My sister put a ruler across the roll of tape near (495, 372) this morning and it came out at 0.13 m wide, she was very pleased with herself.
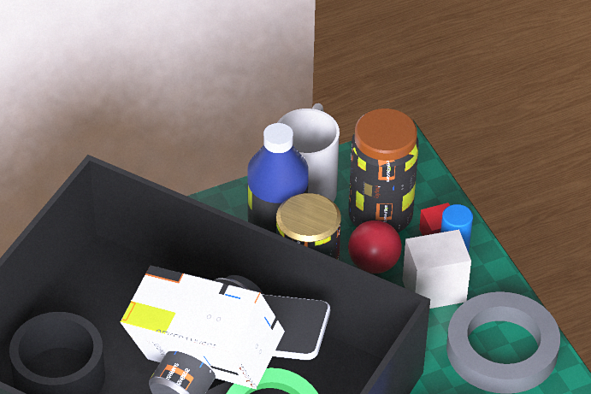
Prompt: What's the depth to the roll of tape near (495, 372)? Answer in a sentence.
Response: That's 2.43 m.

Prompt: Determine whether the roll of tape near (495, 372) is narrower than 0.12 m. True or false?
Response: False

